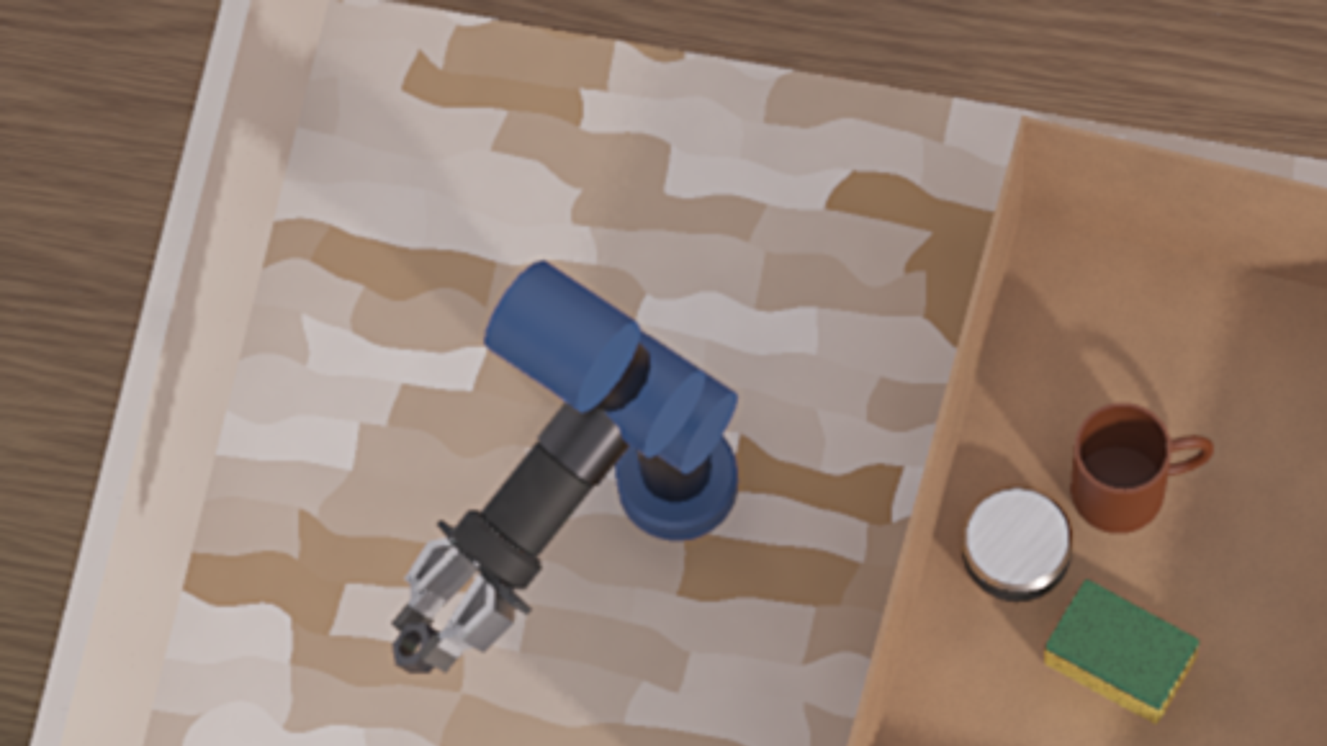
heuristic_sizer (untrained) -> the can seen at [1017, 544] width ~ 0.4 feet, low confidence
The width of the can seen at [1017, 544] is 0.3 feet.
